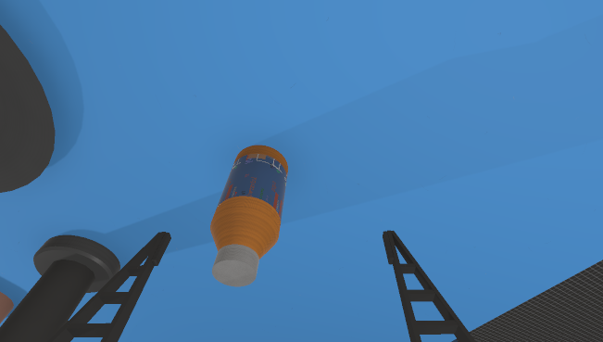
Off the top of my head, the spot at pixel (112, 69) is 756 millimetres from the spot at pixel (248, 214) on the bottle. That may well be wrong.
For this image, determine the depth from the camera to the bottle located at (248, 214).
Approx. 234 millimetres
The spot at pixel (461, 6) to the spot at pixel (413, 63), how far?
Approx. 50 millimetres
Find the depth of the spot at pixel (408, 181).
Approx. 321 millimetres
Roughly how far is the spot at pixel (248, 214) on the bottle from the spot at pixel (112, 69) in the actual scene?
Approx. 167 millimetres
